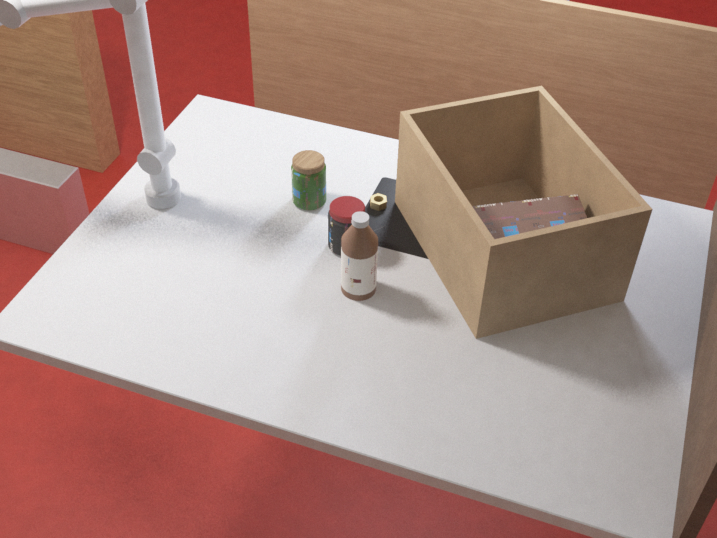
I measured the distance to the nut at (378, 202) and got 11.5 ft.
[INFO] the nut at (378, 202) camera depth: 11.5 ft
